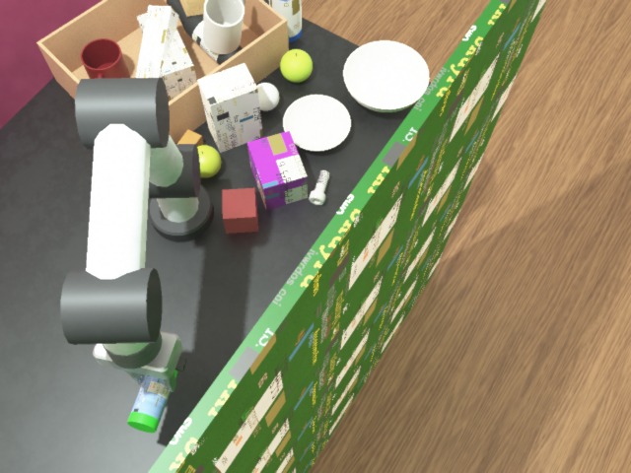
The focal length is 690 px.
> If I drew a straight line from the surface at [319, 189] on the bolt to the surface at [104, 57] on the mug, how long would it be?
around 22.1 inches
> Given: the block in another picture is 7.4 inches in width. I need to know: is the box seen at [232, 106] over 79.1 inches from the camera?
no
